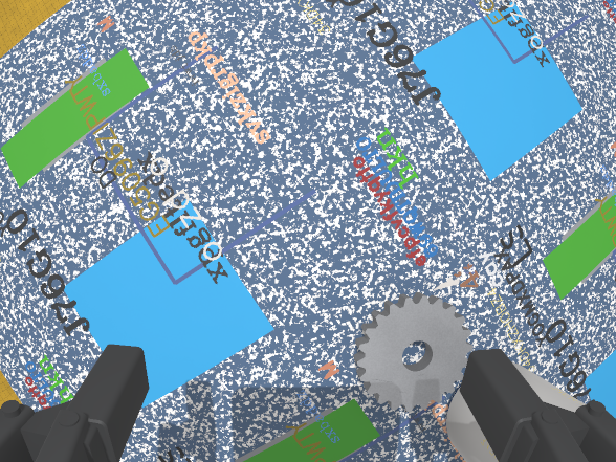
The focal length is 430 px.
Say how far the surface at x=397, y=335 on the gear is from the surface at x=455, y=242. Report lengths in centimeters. 5.1
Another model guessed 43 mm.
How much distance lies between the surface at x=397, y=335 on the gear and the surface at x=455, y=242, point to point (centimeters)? 5.1
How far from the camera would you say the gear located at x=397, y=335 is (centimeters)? 17.9
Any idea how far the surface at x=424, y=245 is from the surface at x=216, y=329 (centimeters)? 10.1
